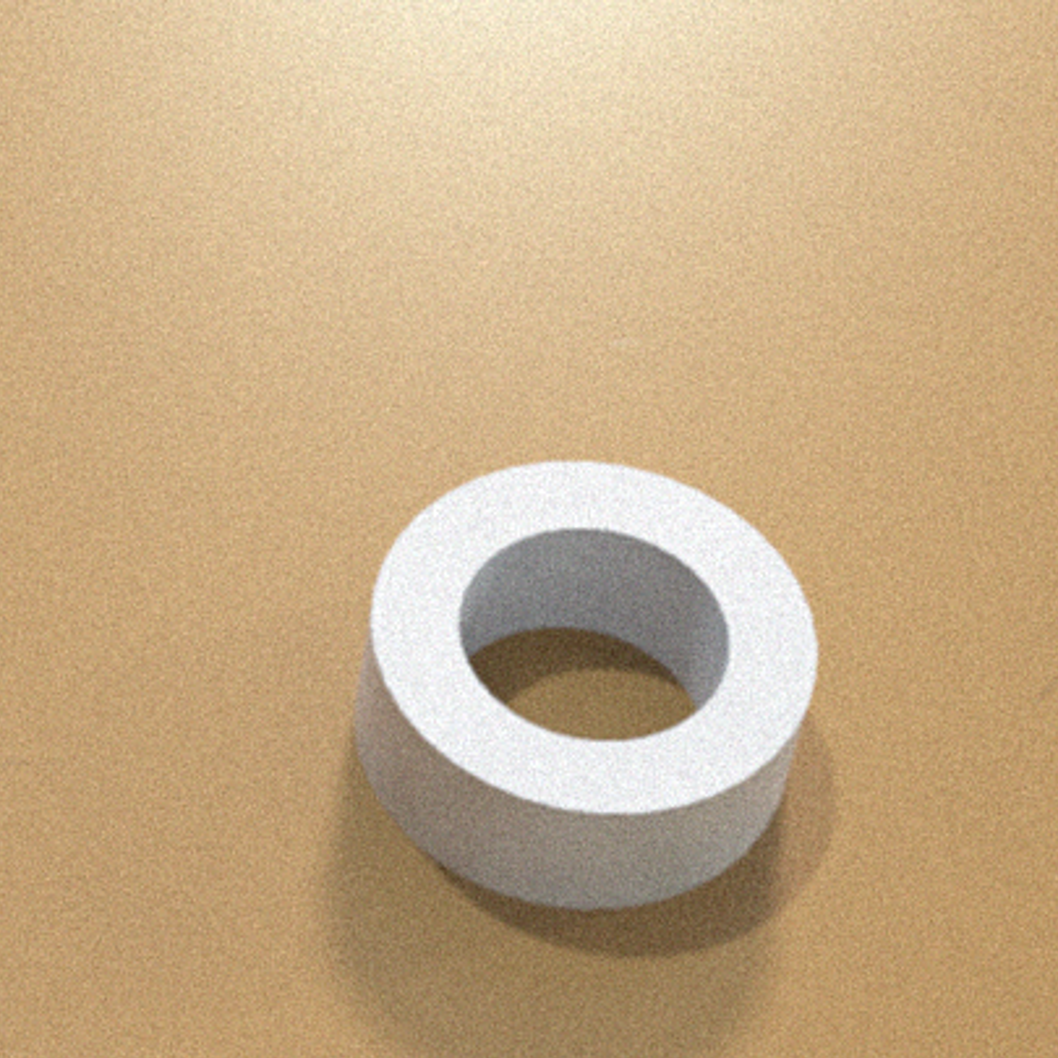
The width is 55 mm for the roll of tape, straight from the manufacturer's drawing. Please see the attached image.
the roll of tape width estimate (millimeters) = 55
